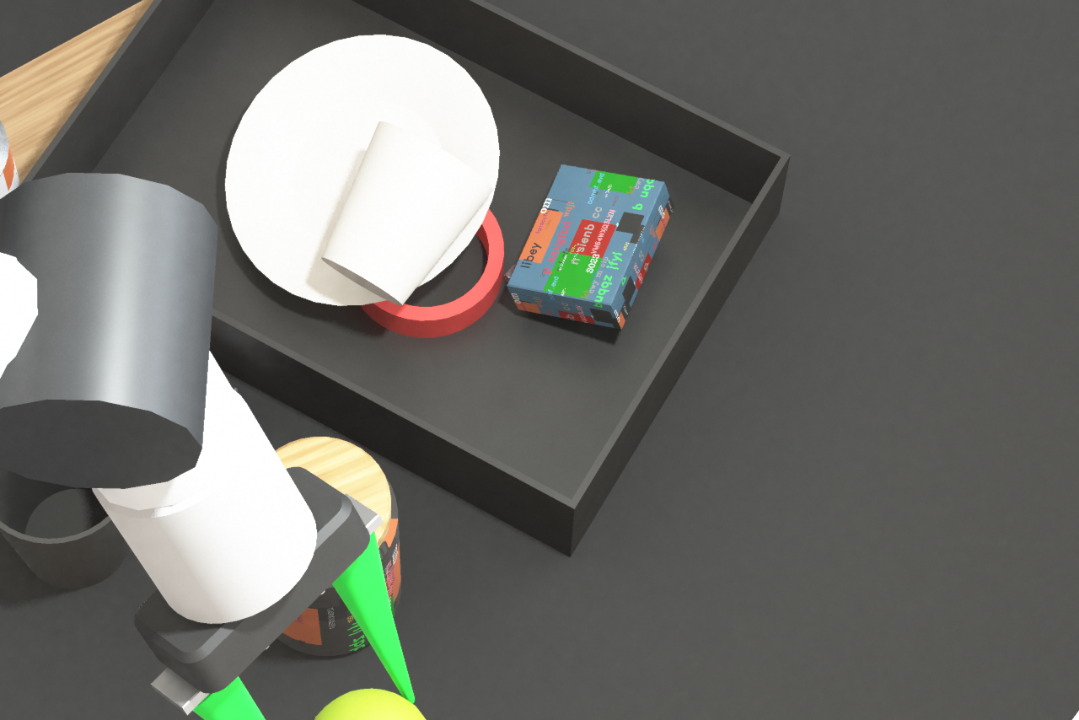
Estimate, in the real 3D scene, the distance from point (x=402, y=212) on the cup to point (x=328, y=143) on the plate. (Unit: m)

0.13 m.

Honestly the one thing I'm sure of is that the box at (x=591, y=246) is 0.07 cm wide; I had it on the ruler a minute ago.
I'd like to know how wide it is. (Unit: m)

That 0.07 cm doesn't fit this picture. I'd estimate 0.07 m.

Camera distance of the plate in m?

1.92 m.

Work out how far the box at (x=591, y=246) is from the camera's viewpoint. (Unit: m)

1.88 m.

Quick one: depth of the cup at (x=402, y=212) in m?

1.82 m.

